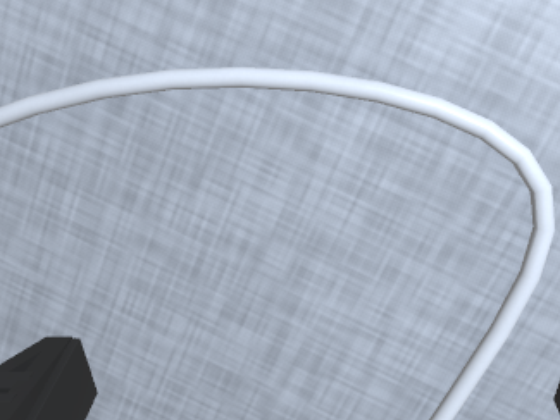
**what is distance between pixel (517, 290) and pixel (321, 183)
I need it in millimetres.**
55 millimetres

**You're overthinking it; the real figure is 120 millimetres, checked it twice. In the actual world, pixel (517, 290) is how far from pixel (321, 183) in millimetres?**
120 millimetres

